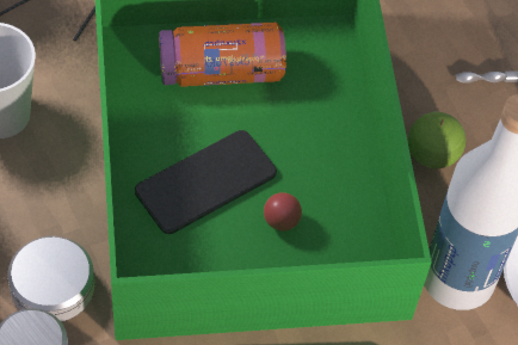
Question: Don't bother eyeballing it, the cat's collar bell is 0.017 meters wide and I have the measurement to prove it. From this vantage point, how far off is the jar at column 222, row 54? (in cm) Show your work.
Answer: Real size ≈ 6.5 cm
Endpoints: (221, 25), (224, 84)
Size in the image = √((224 − 221)² + (84 − 25)²) = 59 px
Focal length ≈ 1380 px
Distance = focal length × real size ÷ size in the image = 1380 × 6.5 ÷ 59 = 152.0 cm
